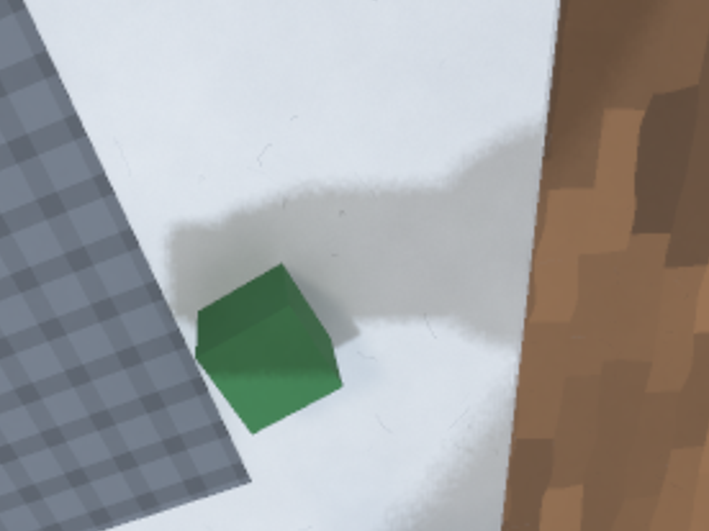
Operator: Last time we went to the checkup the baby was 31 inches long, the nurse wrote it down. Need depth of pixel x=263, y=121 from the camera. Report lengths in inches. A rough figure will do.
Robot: ~9 inches
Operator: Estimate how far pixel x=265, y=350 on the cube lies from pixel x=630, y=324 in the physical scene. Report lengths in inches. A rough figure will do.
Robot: ~33 inches
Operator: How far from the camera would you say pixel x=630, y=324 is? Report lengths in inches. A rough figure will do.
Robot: ~39 inches
